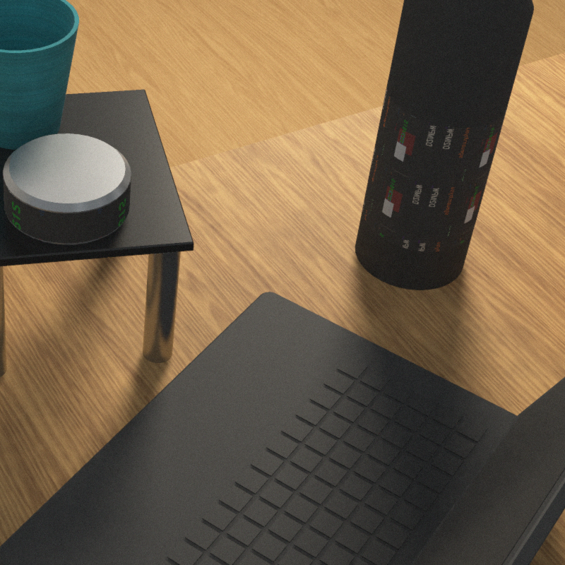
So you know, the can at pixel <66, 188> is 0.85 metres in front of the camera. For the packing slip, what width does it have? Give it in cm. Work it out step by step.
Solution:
Distance from the camera ≈ 85.0 cm (given)
Edges: (3, 189), (130, 189)
Size in the image = 130 - 3 = 127 px
Focal length ≈ 1300 px
Actual size = distance from the camera * size in the image / focal length = 85.0 * 127 / 1300 = 8.3 cm
